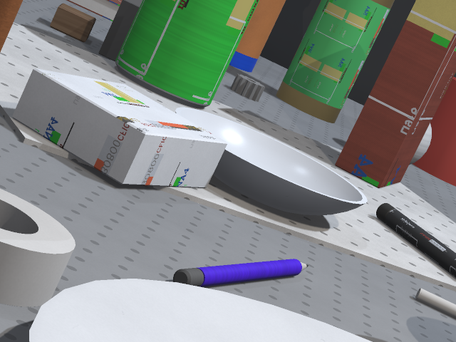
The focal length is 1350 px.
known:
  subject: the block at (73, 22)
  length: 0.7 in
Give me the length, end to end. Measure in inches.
0.7 in.
